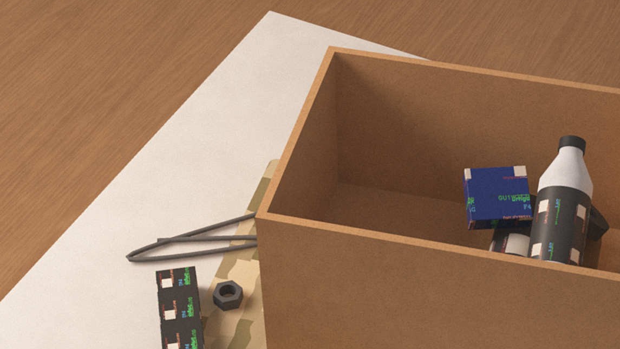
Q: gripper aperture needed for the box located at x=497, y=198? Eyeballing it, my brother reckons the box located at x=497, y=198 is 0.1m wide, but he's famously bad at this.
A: 0.08m
